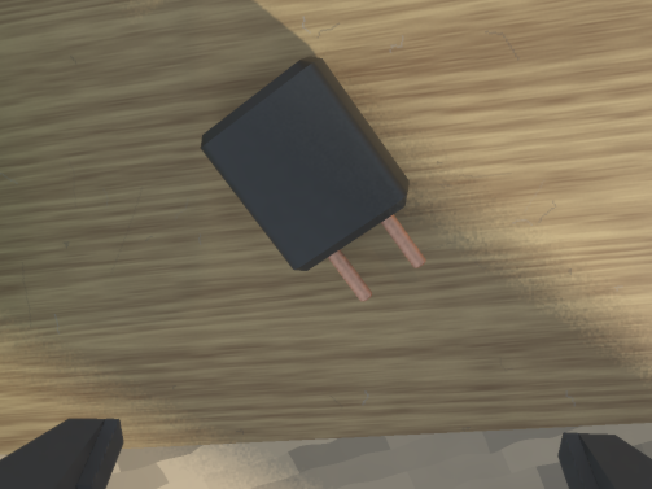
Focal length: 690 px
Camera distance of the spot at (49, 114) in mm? ~211 millimeters.
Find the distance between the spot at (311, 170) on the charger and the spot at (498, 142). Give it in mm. ~55 millimeters.
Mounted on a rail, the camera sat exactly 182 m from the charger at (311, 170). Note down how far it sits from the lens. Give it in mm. About 182 millimeters, going by the photo. Is 182 m a typo?
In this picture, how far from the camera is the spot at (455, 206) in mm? ~202 millimeters.
